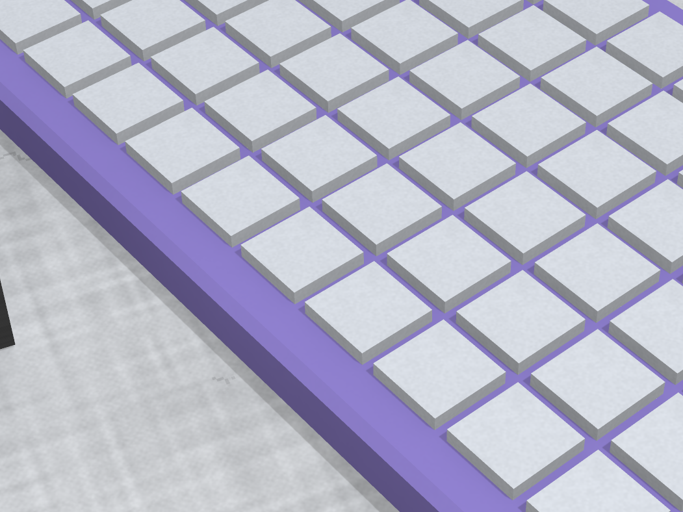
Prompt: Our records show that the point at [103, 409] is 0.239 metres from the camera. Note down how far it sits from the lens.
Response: 0.239 metres

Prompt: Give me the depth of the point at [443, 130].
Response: 0.264 metres

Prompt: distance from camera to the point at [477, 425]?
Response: 0.218 metres

